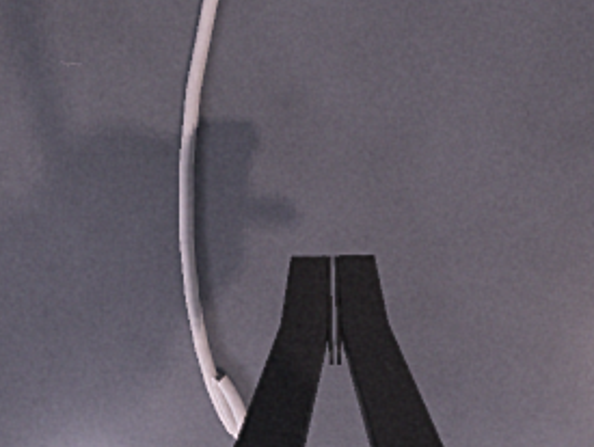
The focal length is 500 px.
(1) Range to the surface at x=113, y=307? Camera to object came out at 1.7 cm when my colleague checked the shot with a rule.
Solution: About 23.4 cm, going by the photo. Is 1.7 cm a typo?
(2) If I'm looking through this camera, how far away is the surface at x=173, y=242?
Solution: Approximately 22.3 cm
